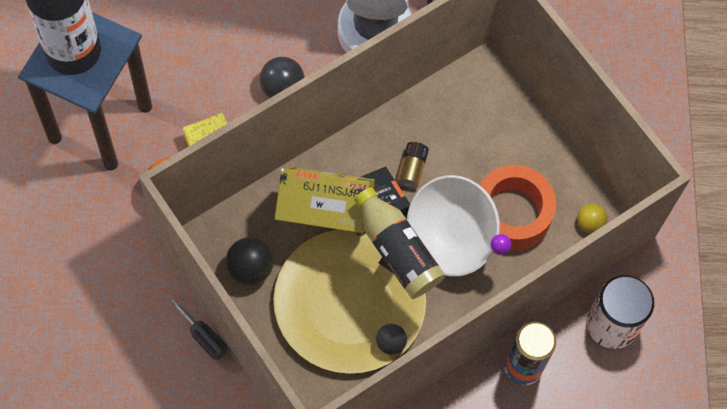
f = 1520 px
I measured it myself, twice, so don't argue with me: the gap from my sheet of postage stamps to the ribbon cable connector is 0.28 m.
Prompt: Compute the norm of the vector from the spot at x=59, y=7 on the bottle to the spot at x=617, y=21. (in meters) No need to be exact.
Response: about 0.9 m

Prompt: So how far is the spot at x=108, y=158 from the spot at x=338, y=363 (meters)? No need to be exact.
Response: about 0.4 m

